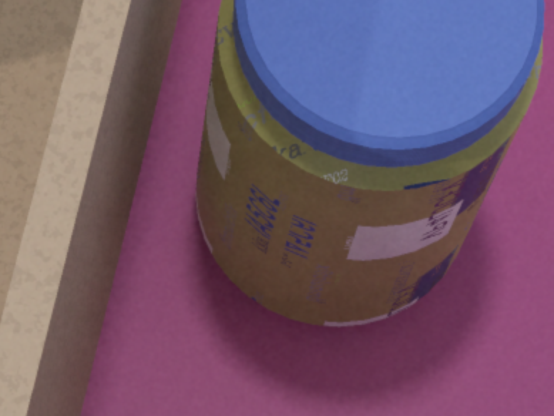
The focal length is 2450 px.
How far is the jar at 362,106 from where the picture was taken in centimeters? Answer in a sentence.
The jar at 362,106 has a depth from the camera of 51.1cm.

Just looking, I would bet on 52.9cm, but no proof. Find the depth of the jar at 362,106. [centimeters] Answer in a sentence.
The jar at 362,106 sits 51.1cm from the camera.

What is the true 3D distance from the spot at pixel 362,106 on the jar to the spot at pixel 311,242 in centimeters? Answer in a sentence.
The vector from the spot at pixel 362,106 on the jar to the spot at pixel 311,242 has a length of 6.4cm.

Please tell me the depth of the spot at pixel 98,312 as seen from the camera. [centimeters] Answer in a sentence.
The depth of the spot at pixel 98,312 is 60cm.

